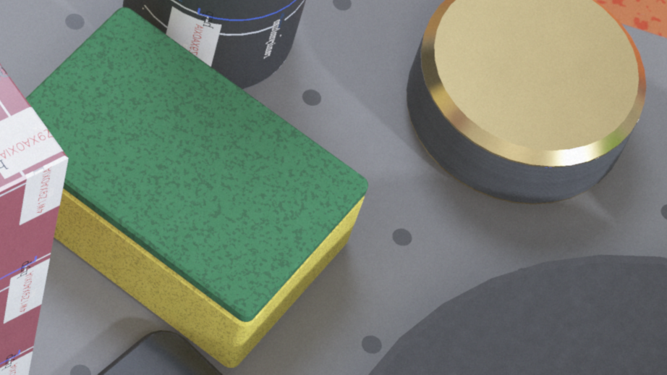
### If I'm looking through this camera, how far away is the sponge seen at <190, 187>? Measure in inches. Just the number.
34.9

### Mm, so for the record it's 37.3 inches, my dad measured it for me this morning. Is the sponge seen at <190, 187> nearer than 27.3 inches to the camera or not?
no

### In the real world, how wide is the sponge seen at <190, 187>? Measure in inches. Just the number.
3.4

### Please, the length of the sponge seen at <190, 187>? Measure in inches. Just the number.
5

